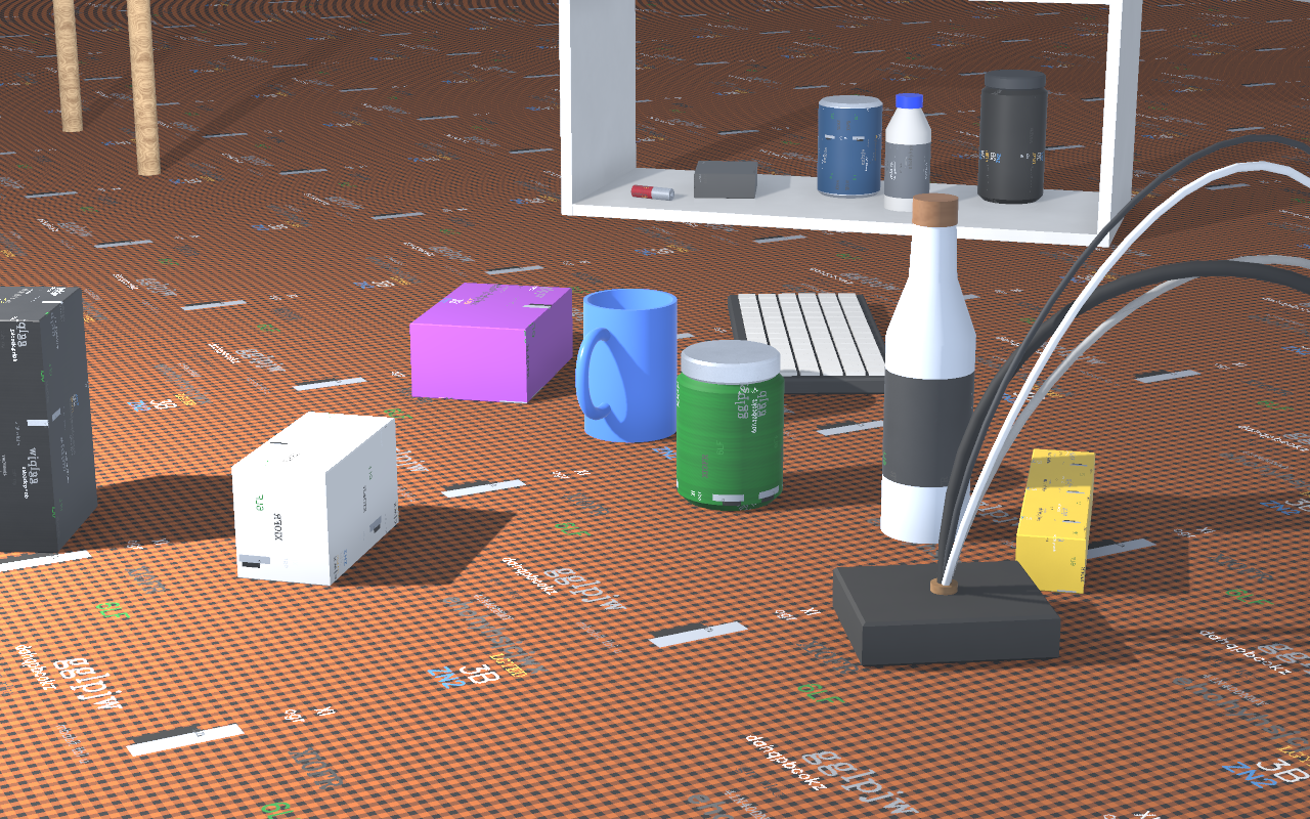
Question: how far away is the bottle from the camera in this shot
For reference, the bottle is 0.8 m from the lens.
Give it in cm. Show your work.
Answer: Distance from the camera ≈ 80.0 cm, as given
Answer: 80.0 cm
